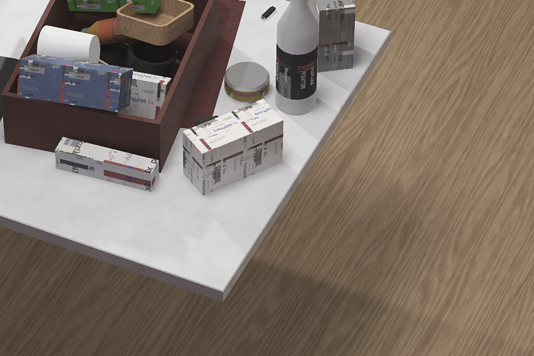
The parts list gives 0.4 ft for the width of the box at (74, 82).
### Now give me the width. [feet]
0.4

